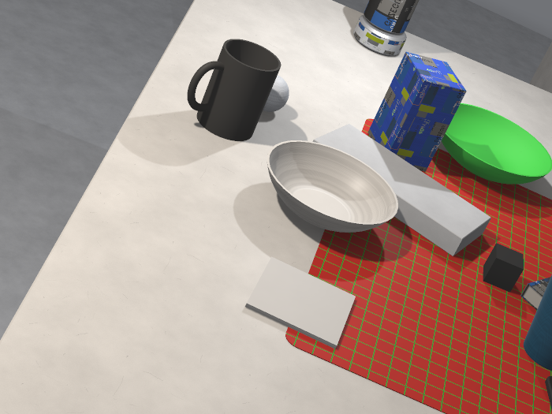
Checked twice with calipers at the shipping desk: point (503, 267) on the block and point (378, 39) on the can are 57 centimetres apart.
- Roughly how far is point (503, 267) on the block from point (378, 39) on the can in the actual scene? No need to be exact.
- 57 centimetres
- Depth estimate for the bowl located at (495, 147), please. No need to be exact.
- about 167 centimetres
